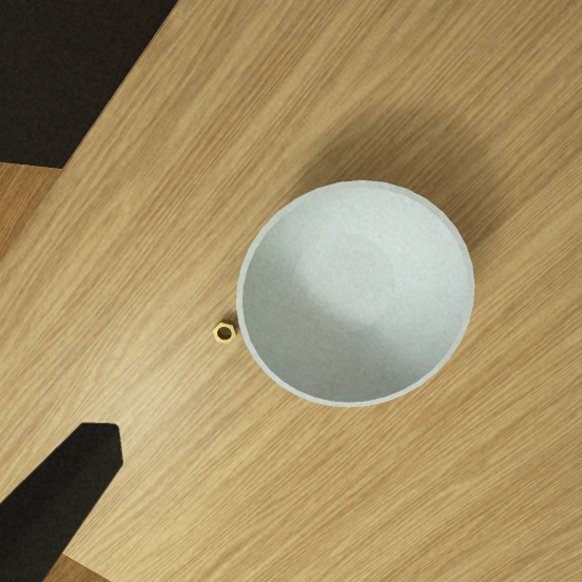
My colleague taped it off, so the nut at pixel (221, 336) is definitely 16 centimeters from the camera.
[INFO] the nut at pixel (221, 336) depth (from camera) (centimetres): 16
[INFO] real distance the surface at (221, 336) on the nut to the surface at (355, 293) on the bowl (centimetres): 6.7
